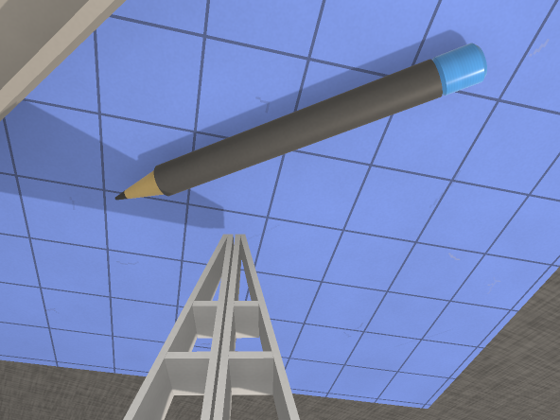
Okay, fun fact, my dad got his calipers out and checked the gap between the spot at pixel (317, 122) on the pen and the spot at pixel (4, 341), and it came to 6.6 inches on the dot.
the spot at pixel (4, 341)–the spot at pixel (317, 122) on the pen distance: 6.6 inches.
